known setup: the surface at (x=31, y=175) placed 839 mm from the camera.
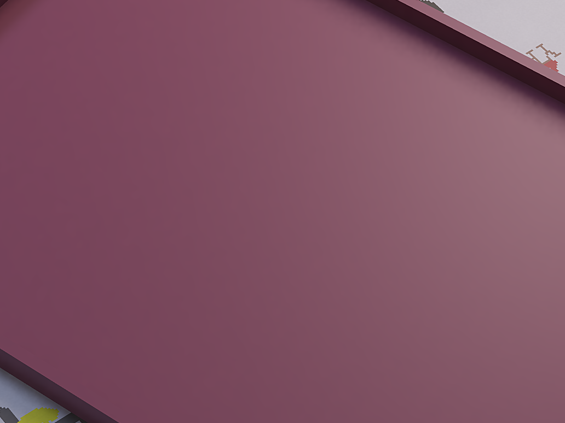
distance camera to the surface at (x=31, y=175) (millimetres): 839
